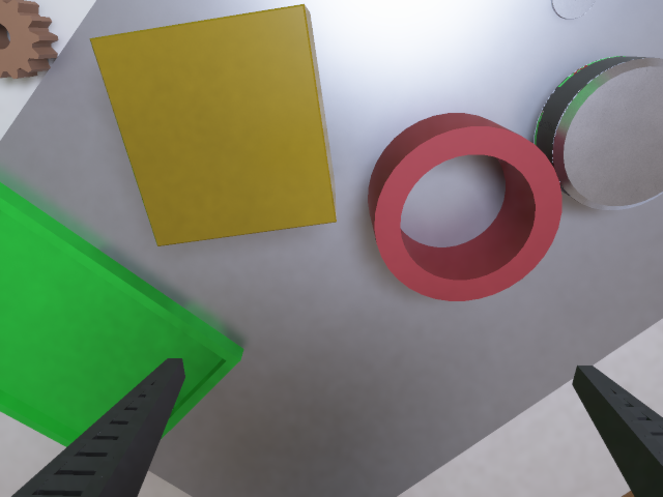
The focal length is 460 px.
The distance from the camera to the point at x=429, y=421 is 39 centimetres.
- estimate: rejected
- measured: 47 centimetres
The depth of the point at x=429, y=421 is 47 centimetres.
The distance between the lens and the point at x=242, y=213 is 28 centimetres.
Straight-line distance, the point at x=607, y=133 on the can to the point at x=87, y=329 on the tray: 44 centimetres.
